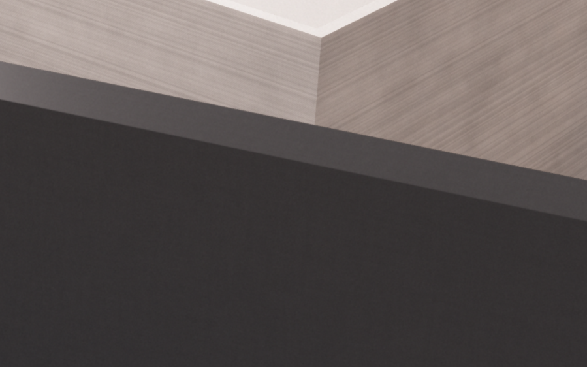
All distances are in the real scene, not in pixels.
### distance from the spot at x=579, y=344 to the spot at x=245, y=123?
approx. 3.6 in

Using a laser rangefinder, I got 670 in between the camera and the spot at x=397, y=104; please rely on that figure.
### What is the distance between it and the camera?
About 35 in, going by the photo. Is 670 in a typo?

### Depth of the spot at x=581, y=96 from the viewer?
approx. 41.1 in

